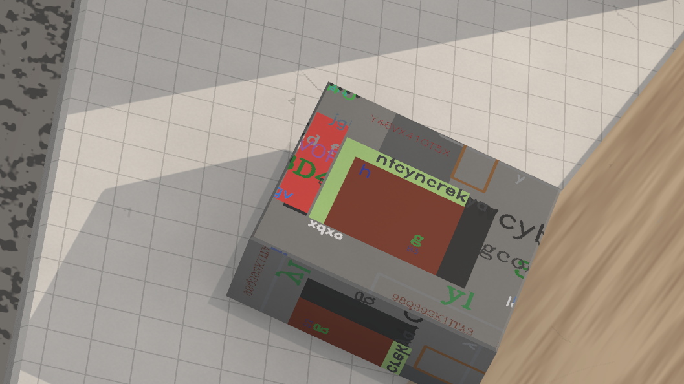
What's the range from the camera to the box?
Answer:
It's roughly 805 mm from the lens.
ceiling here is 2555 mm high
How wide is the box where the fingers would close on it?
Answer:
My estimate is 78 mm.
